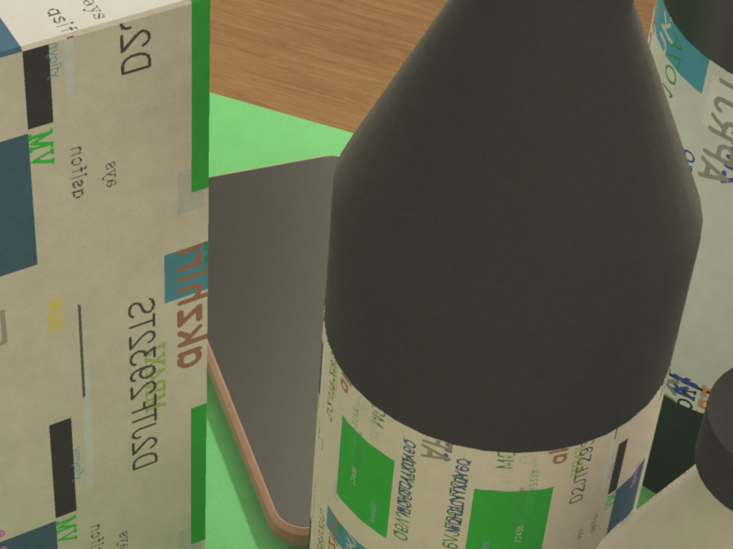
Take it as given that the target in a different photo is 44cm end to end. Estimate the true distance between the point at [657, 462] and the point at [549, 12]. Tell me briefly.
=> From the point at [657, 462] to the point at [549, 12] it is 25.9cm.
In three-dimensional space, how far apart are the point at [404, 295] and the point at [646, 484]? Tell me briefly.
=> The distance from the point at [404, 295] to the point at [646, 484] is 23.2cm.
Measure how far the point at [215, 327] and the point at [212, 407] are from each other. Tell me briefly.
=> Measured in 3D, the distance from the point at [215, 327] to the point at [212, 407] is 2.7cm.
